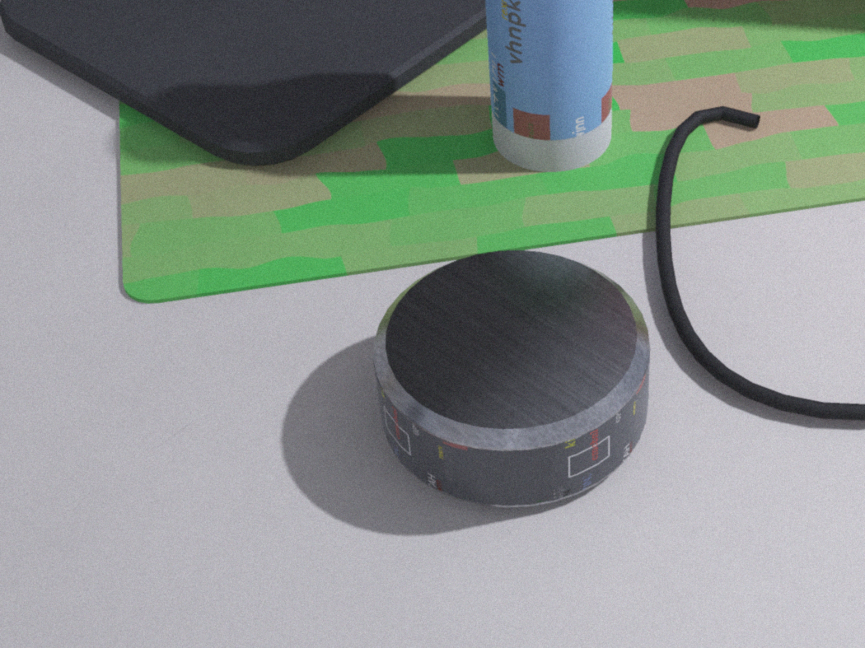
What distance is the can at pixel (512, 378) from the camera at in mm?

Close to 495 mm.

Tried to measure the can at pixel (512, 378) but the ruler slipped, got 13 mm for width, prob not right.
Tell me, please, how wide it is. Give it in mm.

82 mm

